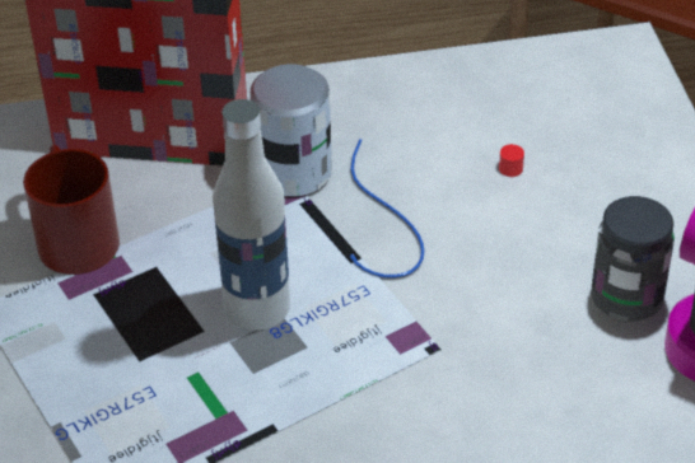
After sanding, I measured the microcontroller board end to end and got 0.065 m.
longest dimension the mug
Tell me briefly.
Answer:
Probably 0.11 m.
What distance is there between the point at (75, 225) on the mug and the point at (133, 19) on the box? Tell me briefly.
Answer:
About 0.19 m, straight-line.
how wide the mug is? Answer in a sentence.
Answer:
My estimate is 0.07 m.
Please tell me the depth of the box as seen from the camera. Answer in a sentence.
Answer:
It's 1.47 m away.
